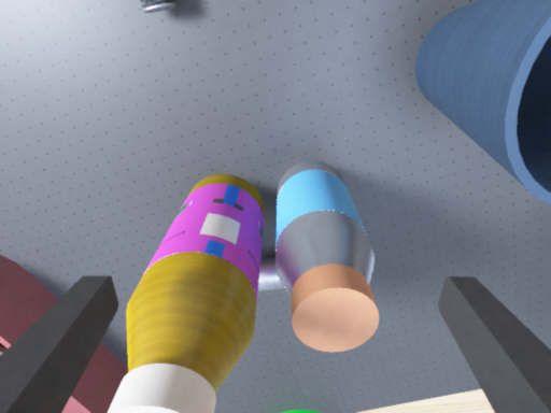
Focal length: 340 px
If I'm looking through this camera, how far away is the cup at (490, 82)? 10 centimeters from the camera.
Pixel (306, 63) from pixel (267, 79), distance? Around 2.2 centimeters, point to point.
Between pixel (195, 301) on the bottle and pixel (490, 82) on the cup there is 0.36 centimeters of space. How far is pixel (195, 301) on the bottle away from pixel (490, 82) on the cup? About 11.4 centimeters, going by the photo. Is 0.36 centimeters a typo?
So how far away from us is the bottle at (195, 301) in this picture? I'd estimate 11.8 centimeters.
